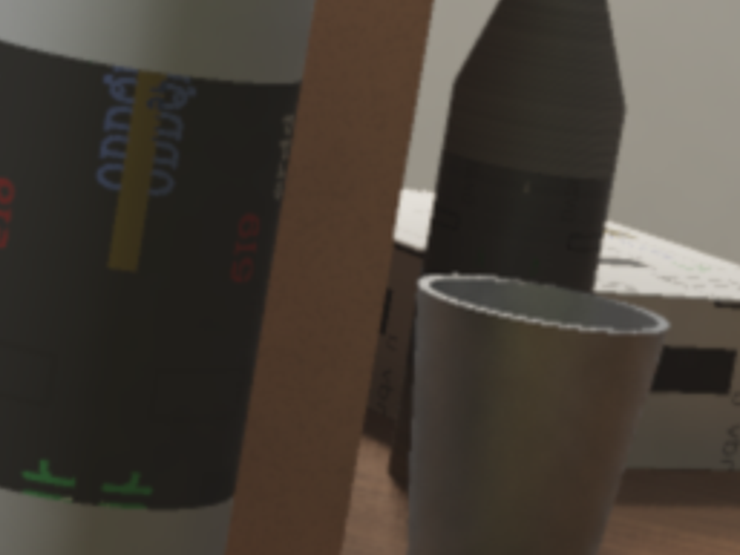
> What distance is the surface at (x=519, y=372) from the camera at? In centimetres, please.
about 100.4 cm
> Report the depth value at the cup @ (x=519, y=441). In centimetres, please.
about 100.9 cm
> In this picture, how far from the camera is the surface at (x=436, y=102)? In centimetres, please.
about 456.1 cm
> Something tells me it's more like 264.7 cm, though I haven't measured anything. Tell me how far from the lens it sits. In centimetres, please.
about 456.1 cm
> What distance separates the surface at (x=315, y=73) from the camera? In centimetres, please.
about 102.6 cm
